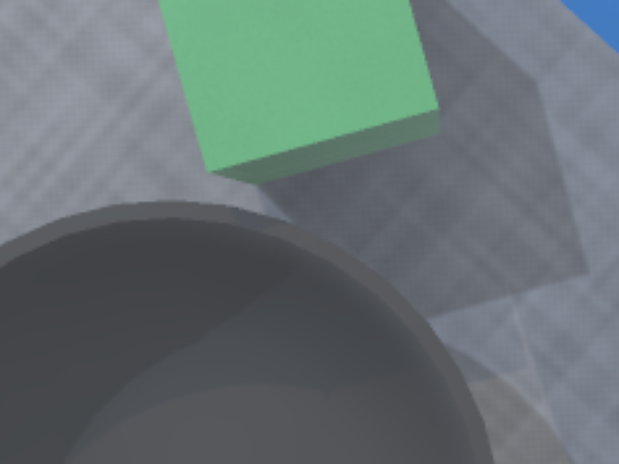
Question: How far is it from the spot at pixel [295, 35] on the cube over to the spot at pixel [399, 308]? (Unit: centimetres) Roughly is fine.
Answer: Looks like 5cm.

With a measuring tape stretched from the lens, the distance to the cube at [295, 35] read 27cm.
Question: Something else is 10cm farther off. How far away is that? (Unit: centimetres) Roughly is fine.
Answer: It works out to 37cm.

